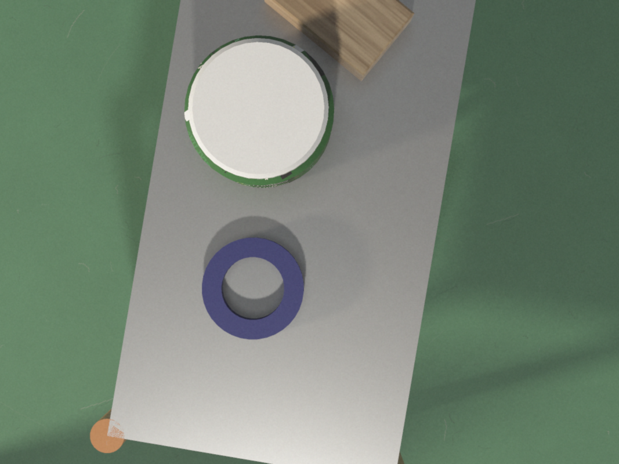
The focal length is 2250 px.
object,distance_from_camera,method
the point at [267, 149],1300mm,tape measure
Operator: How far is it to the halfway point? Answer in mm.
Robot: That would be 650 millimetres.
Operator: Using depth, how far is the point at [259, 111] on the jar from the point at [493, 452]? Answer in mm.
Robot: 740 millimetres
